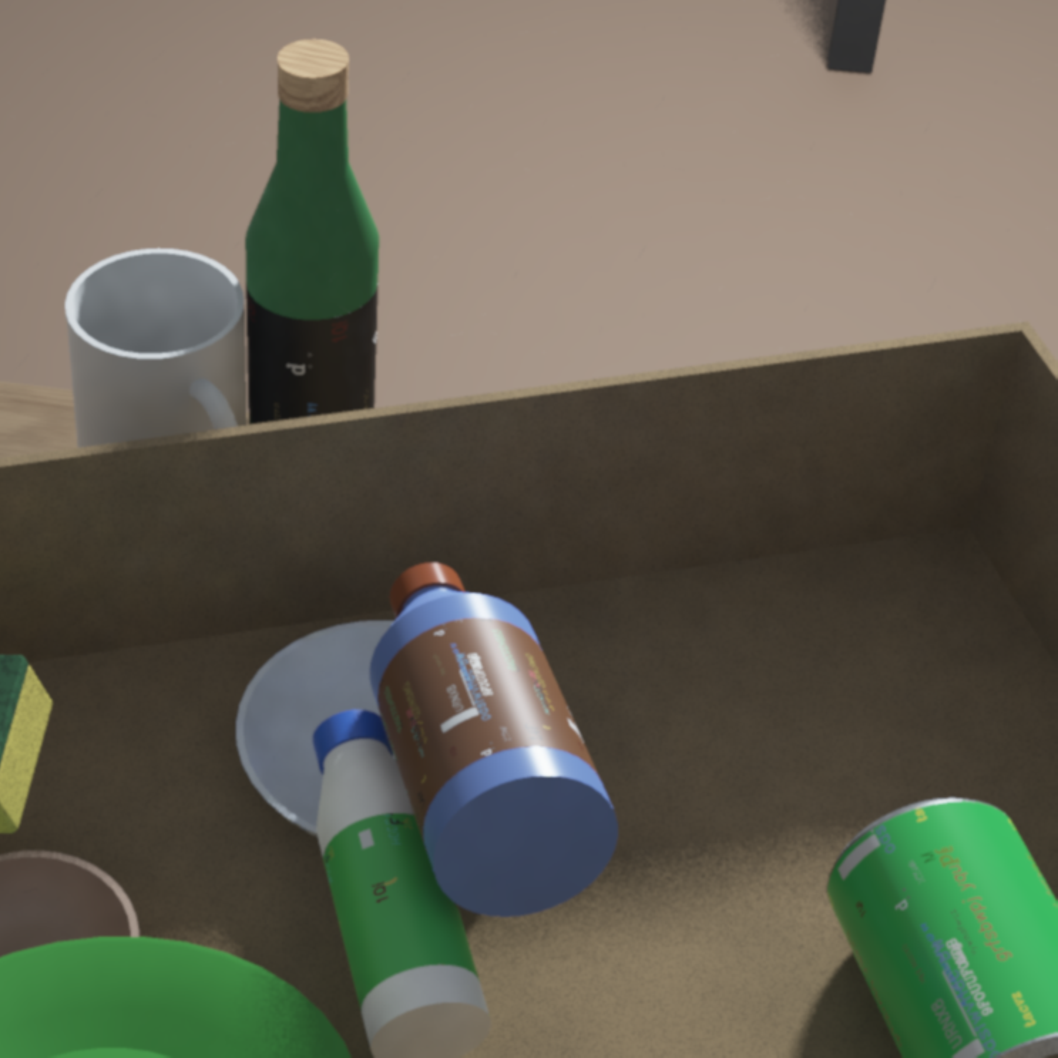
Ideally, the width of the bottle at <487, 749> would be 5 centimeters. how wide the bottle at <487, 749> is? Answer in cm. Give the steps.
Depth ≈ 82.2 cm
Edges: (398, 766), (566, 707)
Span in pixels = √((566 - 398)² + (766 - 707)²) = 178 px
Focal length ≈ 2250 px
Actual span = depth × span in pixels / focal length = 82.2 × 178 / 2250 = 6.5 cm
